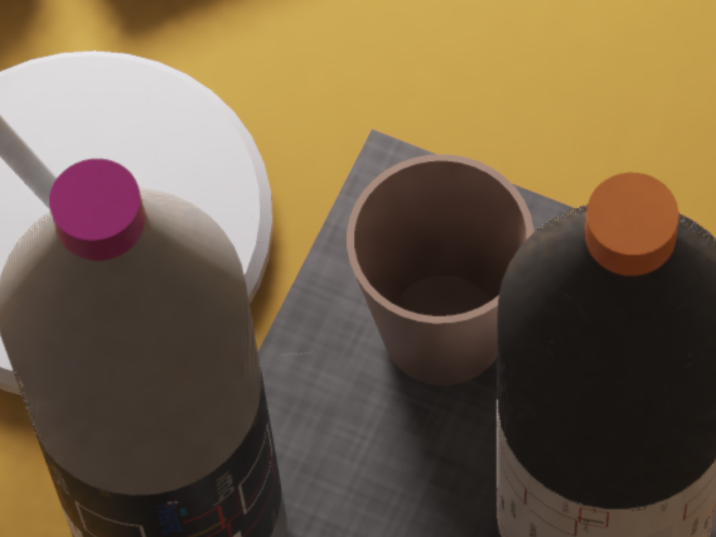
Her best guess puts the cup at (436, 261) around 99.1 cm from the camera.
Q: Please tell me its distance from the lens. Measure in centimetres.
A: 131.2 cm.
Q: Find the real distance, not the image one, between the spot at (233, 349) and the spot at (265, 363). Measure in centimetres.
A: 24.8 cm.
